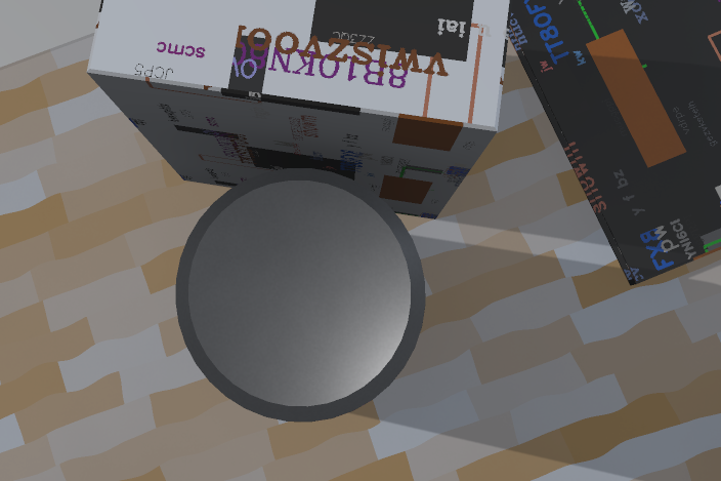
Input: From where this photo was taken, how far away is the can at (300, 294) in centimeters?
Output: 28
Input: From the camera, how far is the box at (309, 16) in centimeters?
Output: 25.2
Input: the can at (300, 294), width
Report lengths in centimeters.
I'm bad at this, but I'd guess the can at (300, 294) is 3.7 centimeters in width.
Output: 6.5
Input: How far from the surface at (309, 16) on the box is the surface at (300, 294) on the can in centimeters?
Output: 7.5
